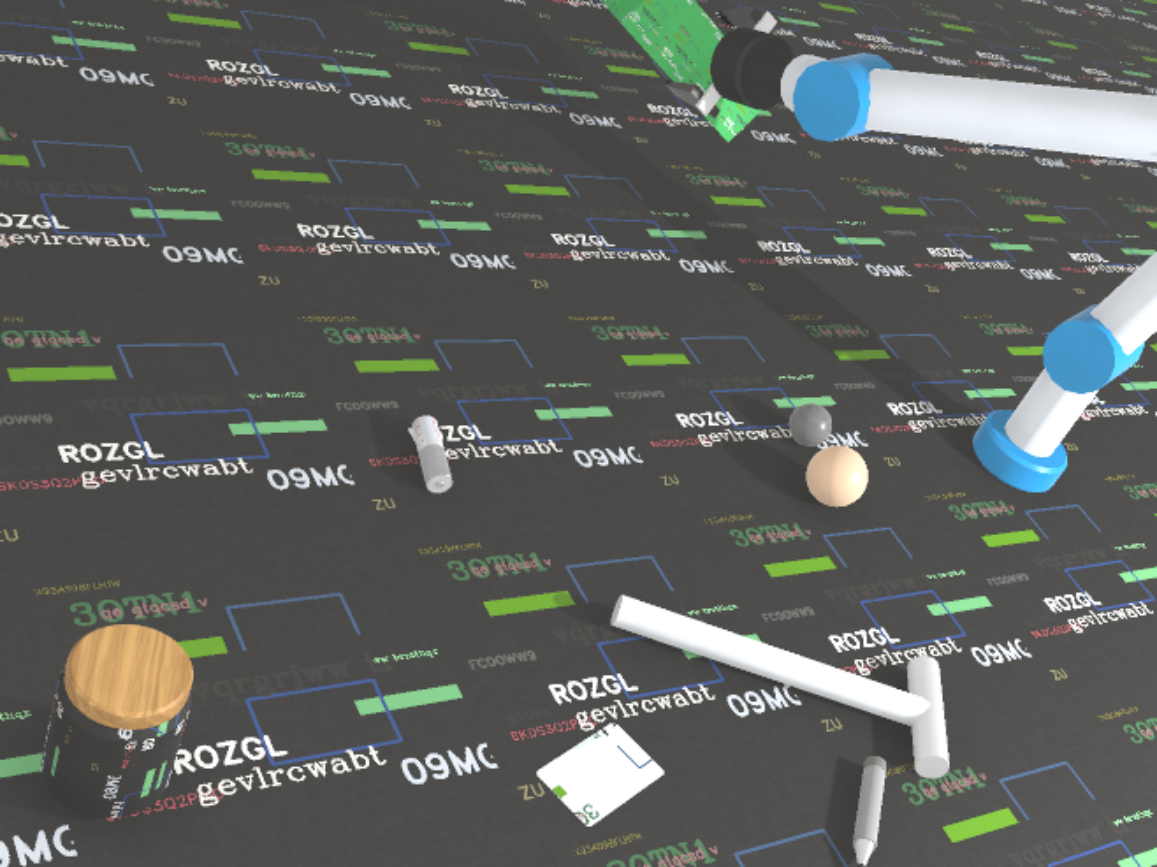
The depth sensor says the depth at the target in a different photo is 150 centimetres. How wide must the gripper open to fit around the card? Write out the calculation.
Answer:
Distance from the camera ≈ 105.2 cm
Endpoints: (580, 744), (622, 803)
Size in pixels = √((622 − 580)² + (803 − 744)²) = 72 px
Focal length ≈ 1500 px
Actual size = distance from the camera × size in pixels / focal length = 105.2 × 72 / 1500 = 5.0 cm
